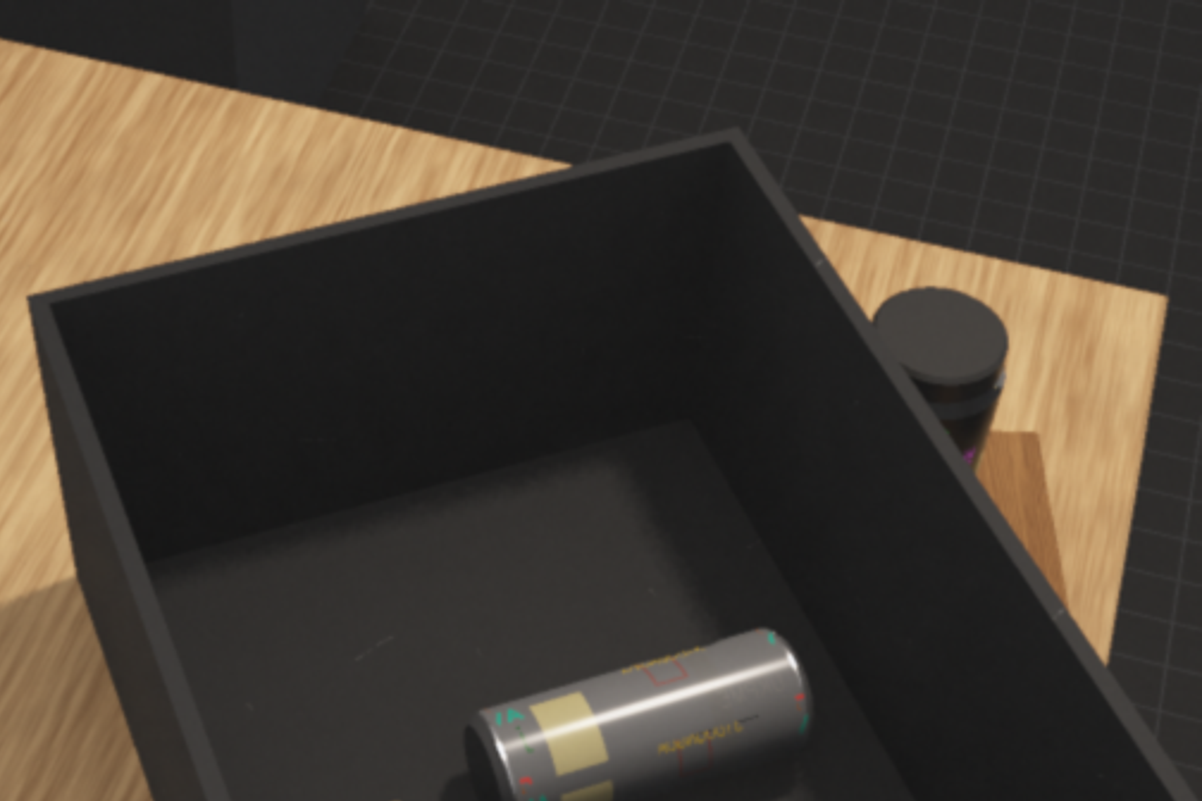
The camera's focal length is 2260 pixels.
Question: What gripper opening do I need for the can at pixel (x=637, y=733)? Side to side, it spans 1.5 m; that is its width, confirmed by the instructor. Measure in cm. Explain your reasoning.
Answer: 1.5 m can't be right, so I'll go by the picture.
Depth ≈ 89.5 cm
Endpoints: (621, 671), (658, 794)
Size in pixels = sqrt((658 - 621)^2 + (794 - 671)^2) = 128 px
True size = depth * size in pixels / focal length = 89.5 * 128 / 2260 = 5.1 cm
